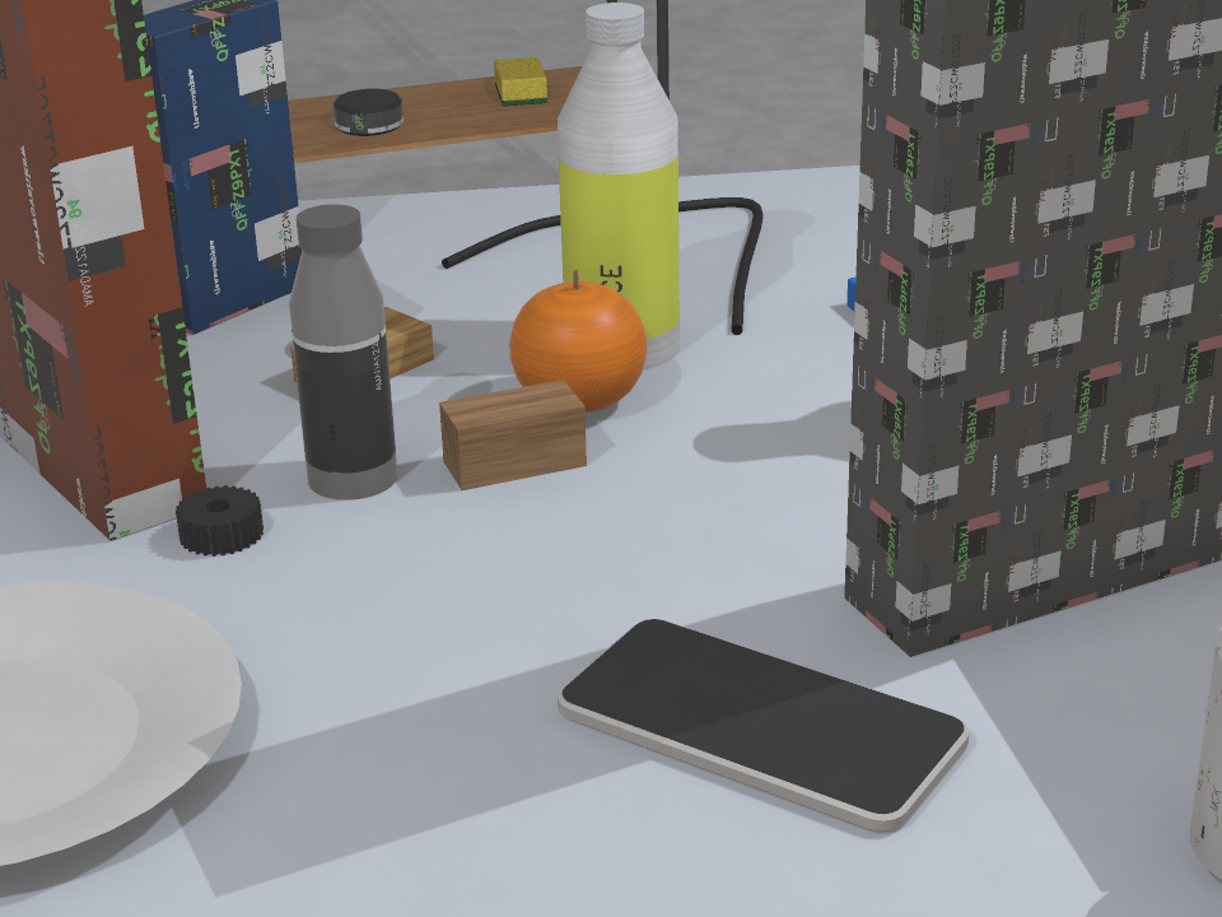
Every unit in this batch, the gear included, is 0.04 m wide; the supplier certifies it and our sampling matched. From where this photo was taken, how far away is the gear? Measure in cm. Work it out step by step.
Real size ≈ 4.0 cm (from the question)
Endpoints: (178, 526), (262, 516)
Apparent size = √((262 − 178)² + (526 − 516)²) = 85 px
Focal length ≈ 2070 px
Depth = focal length × real size / apparent size = 2070 × 4.0 / 85 = 97.4 cm
